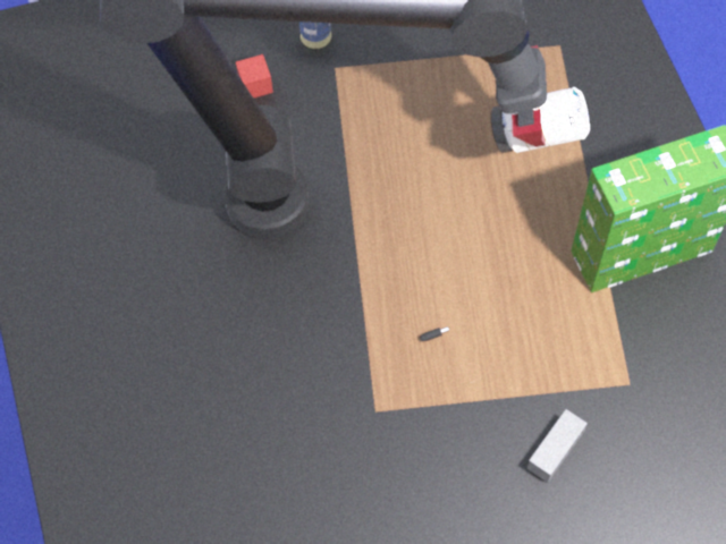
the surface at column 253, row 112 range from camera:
5.2 feet
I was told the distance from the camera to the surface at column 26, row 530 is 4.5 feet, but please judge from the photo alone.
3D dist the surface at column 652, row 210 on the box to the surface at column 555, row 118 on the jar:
0.6 feet
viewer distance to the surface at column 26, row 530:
7.8 feet
